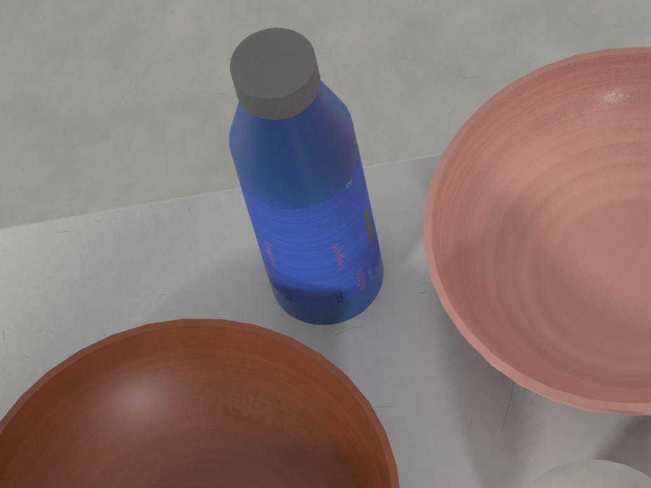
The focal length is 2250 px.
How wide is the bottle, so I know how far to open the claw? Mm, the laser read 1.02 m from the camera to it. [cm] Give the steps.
Distance from the camera ≈ 102.0 cm (as stated)
Edge pixels: (242, 191), (360, 161)
Size in the image = √((360 − 242)² + (191 − 161)²) = 122 px
Real size = distance from the camera × size in the image / focal length = 102.0 × 122 / 2250 = 5.5 cm
